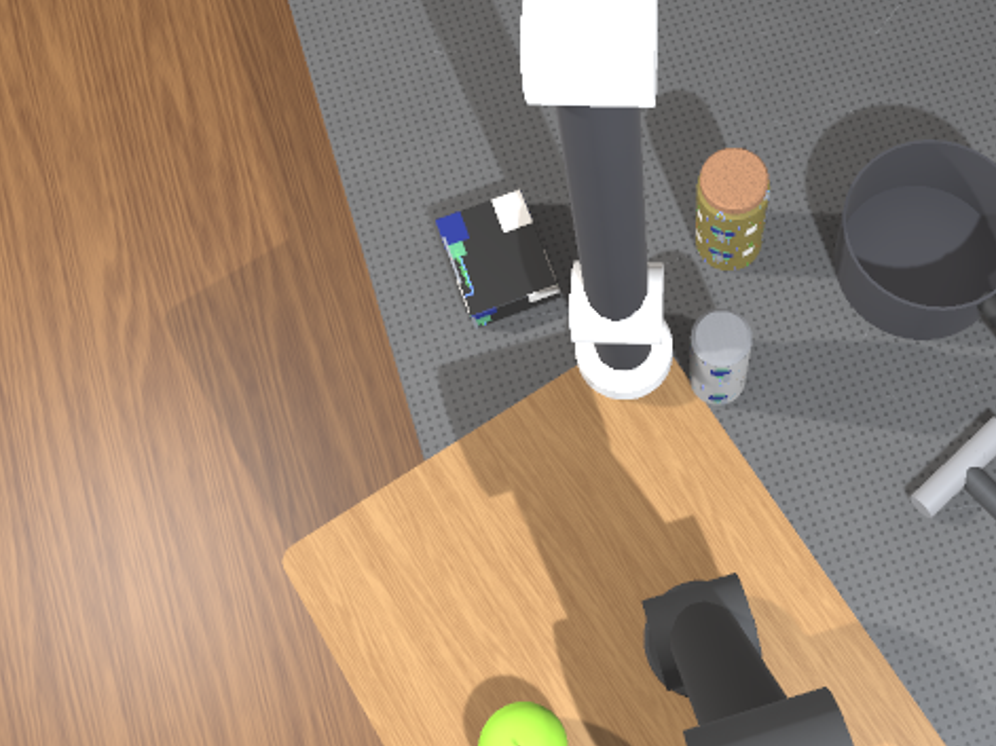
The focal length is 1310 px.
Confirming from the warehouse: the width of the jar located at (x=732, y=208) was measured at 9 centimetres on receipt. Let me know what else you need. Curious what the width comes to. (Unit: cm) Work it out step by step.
Real span ≈ 9.0 cm (as stated)
So the width is 9.0 cm.
